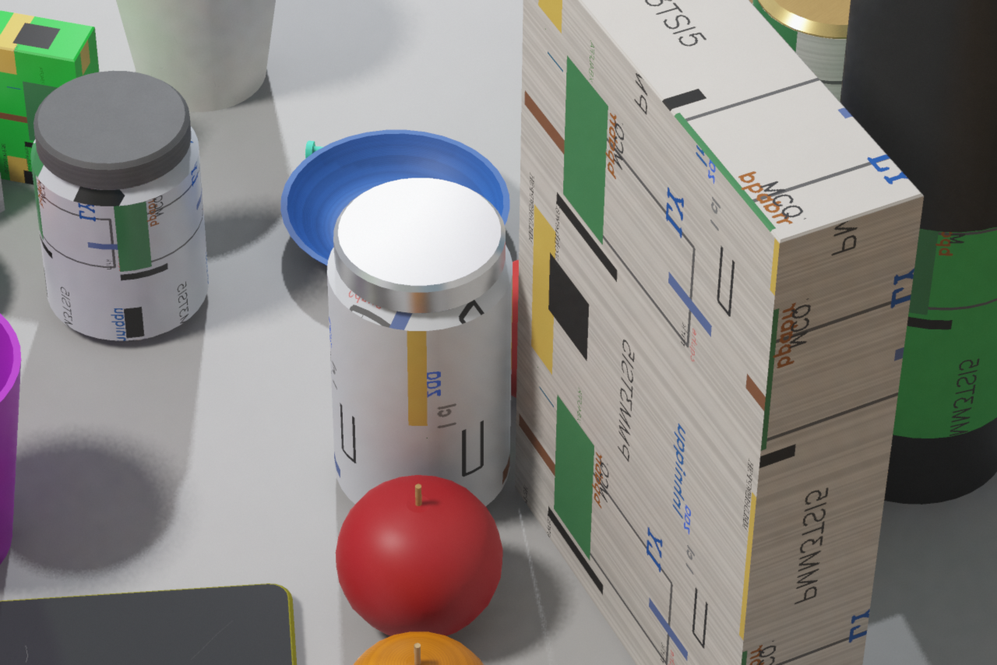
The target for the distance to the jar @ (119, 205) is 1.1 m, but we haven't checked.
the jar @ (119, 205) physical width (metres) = 0.07
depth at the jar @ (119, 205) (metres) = 1.38
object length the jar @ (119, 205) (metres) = 0.12
